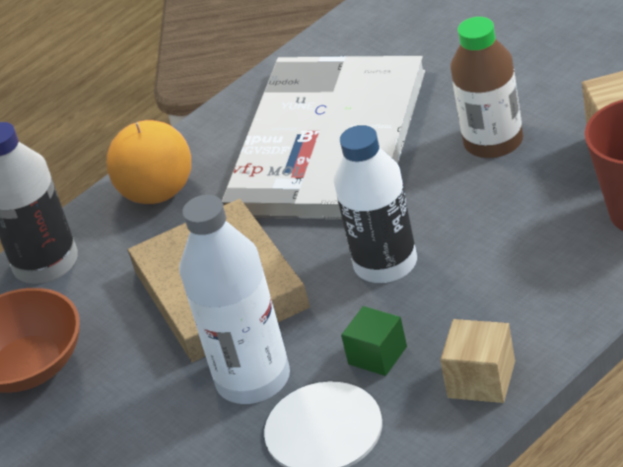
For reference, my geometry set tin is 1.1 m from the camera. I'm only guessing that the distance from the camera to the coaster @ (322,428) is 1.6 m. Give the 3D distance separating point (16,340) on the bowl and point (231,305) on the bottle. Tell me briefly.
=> About 0.25 m.
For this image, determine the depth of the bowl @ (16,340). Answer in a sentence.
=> The depth is 1.52 m.
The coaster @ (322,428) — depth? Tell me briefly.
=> Depth: 1.38 m.
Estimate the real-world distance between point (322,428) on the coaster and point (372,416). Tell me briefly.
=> Somewhere around 0.04 m.
